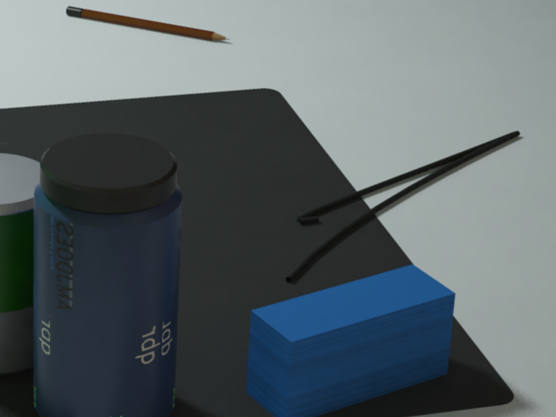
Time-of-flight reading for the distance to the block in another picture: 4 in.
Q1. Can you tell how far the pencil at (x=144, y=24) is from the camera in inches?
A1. approx. 65.3 in

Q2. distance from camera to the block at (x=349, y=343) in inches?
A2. approx. 45.1 in

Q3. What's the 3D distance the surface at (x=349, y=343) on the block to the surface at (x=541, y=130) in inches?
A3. approx. 16.9 in

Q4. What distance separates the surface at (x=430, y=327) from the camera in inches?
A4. approx. 46.5 in

